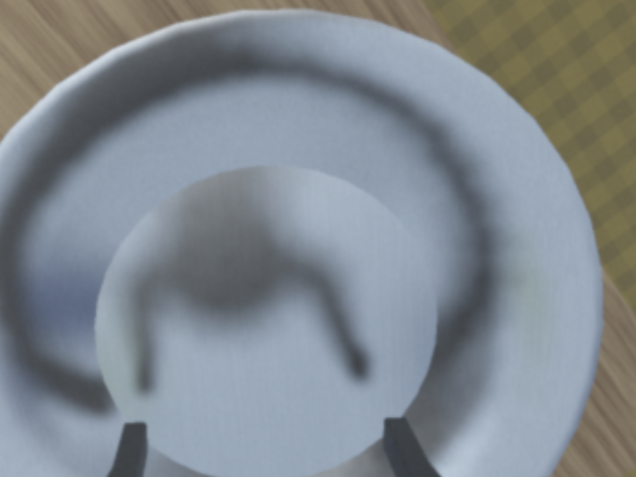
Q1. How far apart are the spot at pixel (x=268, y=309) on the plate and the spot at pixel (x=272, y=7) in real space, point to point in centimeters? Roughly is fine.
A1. 8 centimetres

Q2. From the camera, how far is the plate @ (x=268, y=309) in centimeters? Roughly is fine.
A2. 18 centimetres

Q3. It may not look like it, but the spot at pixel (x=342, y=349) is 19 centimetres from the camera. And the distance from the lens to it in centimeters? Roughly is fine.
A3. 19 centimetres

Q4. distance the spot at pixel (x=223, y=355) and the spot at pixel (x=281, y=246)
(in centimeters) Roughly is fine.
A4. 4 centimetres

